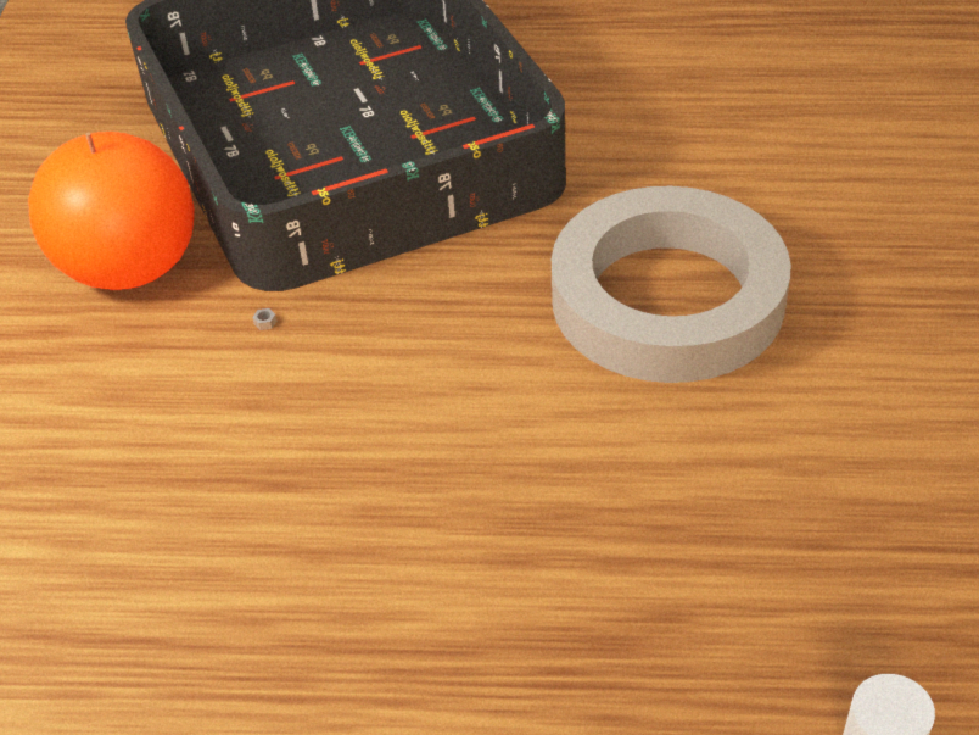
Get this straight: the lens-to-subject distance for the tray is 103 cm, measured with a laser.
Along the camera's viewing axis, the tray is 103 cm out.
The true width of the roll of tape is 14.5 cm.
